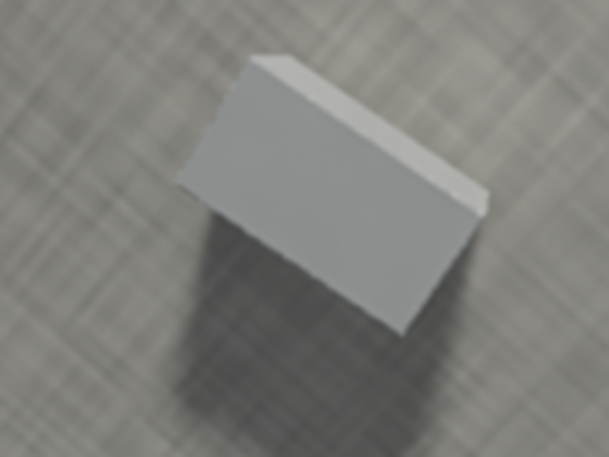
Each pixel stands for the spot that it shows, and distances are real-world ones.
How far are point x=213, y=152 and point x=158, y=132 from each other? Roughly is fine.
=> approx. 4 cm
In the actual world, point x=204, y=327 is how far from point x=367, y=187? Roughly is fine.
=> approx. 6 cm
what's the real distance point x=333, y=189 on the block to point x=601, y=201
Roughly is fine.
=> approx. 6 cm
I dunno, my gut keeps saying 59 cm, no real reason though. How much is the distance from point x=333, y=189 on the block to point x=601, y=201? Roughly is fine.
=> approx. 6 cm
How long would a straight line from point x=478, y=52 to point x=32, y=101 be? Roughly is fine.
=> approx. 9 cm
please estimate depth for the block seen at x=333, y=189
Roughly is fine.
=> approx. 19 cm
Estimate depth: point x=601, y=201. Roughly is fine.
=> approx. 22 cm
